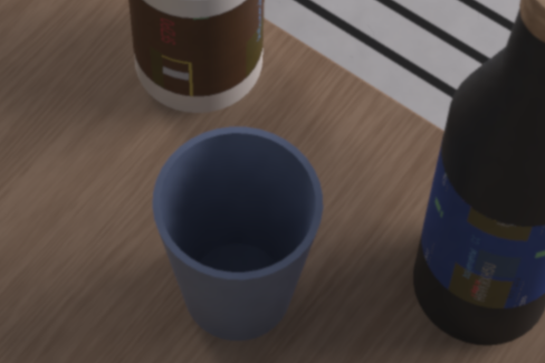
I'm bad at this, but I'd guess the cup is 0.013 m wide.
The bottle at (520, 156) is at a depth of 0.551 m.
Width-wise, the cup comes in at 0.065 m.
